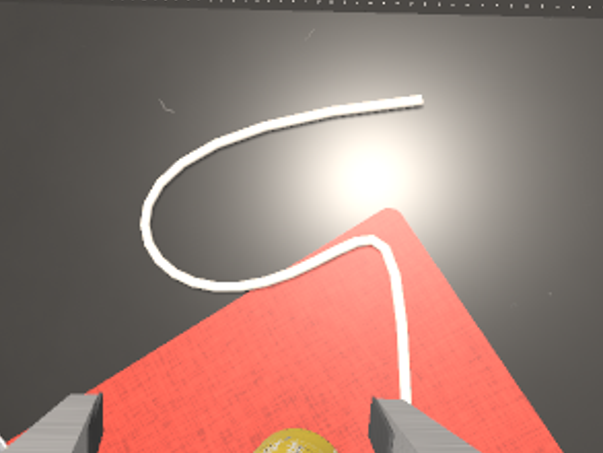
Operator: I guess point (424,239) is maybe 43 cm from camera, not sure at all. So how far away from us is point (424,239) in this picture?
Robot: 36 cm.
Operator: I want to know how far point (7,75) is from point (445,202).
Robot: 30 cm.
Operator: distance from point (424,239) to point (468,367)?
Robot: 7 cm.
